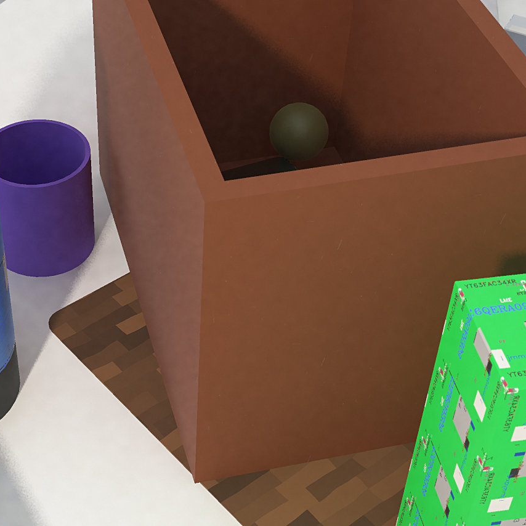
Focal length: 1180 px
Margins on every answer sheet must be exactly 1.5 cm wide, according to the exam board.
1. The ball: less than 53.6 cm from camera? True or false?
false
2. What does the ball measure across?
4.2 cm
